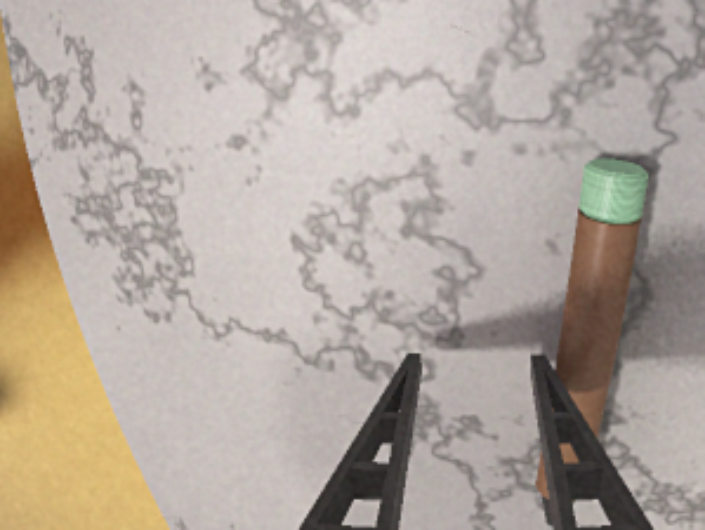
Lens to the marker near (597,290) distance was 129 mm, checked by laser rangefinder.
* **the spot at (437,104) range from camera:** 141 mm
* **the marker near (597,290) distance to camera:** 129 mm
